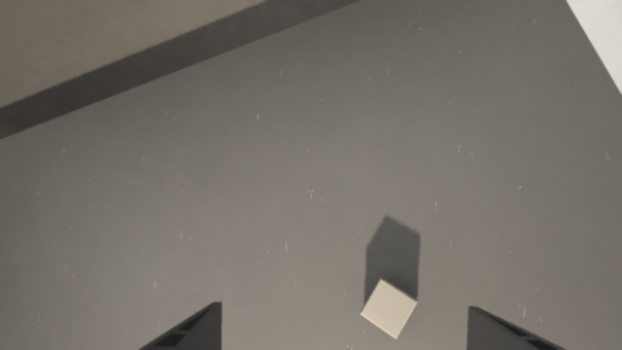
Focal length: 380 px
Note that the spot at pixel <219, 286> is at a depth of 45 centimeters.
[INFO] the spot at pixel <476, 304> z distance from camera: 37.8 centimeters
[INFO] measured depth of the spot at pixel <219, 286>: 45 centimeters
